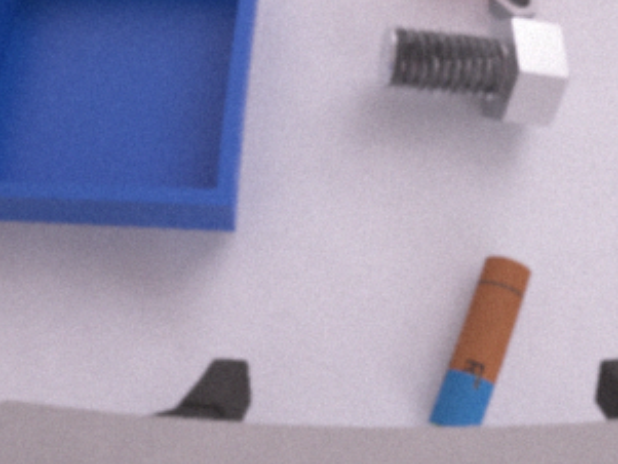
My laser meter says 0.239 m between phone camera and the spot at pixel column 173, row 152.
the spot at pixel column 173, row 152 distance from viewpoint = 0.239 m
